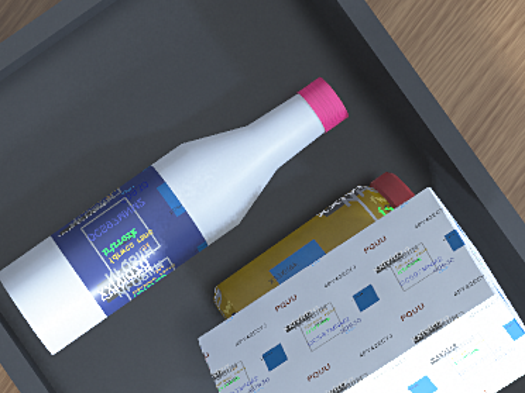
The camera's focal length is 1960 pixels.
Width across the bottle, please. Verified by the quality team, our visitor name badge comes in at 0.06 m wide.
0.057 m
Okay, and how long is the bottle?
0.232 m
